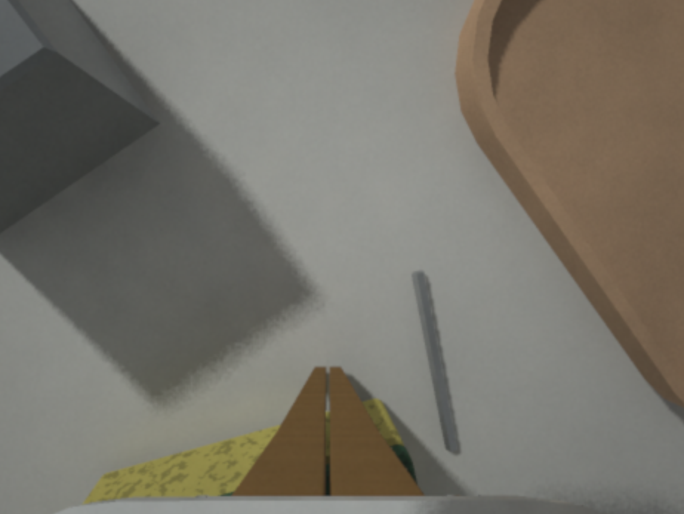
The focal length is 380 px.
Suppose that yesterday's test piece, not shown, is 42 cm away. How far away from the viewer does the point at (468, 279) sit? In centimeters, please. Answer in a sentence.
The point at (468, 279) sits about 12 cm away.
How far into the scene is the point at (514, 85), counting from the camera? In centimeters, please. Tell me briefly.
Roughly 11 cm.
